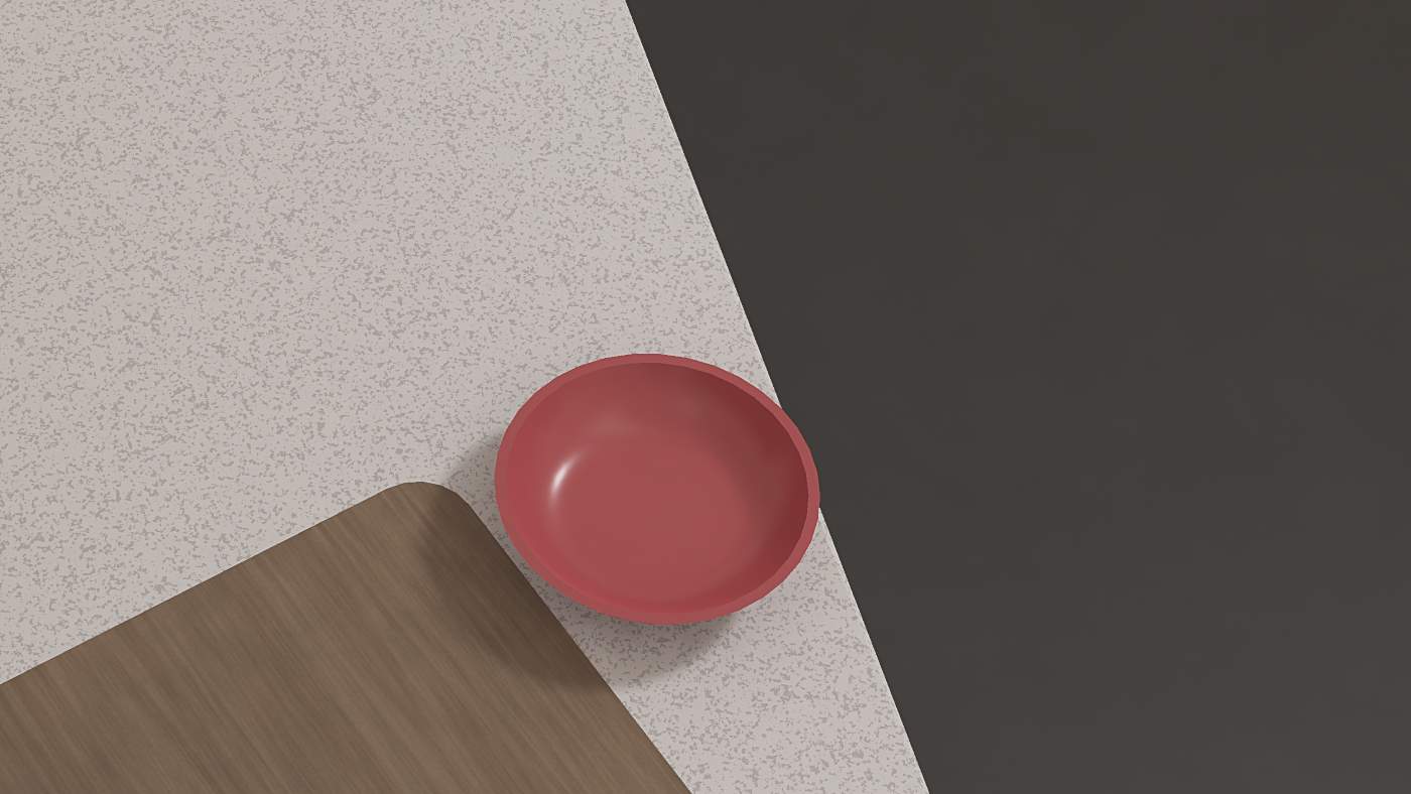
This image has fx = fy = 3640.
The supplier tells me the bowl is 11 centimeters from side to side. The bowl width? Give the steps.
Real span ≈ 11.0 cm, as given
There's nothing to calculate: the width is 11.0 cm.
